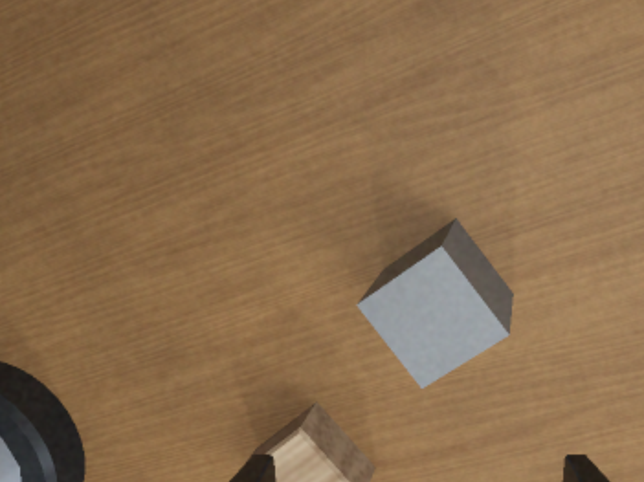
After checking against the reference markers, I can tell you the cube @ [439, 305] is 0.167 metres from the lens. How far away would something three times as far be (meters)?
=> 0.501 metres
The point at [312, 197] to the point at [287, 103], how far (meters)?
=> roughly 0.032 metres
